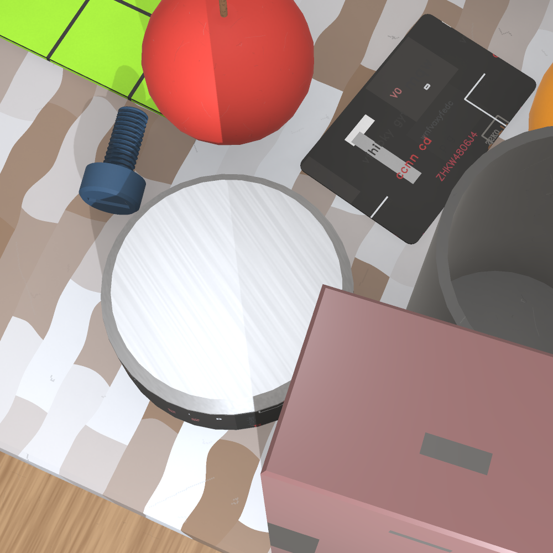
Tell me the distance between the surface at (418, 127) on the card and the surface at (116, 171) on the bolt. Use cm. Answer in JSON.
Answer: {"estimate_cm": 11.7}
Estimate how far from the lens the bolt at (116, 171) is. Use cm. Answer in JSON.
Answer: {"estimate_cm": 37.7}
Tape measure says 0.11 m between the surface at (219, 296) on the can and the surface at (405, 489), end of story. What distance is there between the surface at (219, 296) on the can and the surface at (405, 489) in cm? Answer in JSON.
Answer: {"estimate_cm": 11}
